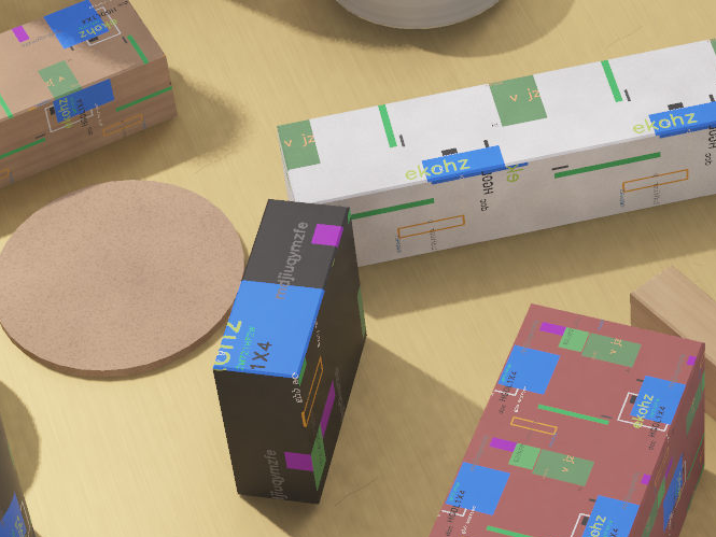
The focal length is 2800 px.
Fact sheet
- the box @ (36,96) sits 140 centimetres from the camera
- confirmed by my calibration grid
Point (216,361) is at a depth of 121.3 centimetres.
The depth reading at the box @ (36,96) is 140 centimetres.
